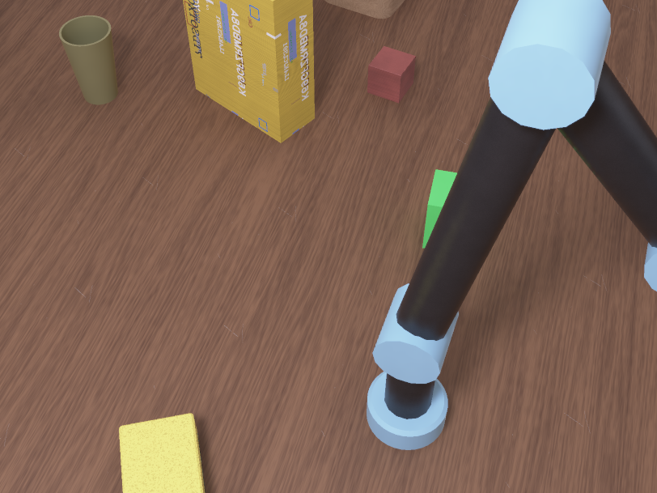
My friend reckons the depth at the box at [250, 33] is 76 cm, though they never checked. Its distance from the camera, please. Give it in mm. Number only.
1047
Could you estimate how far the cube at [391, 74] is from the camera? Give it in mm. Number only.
1167
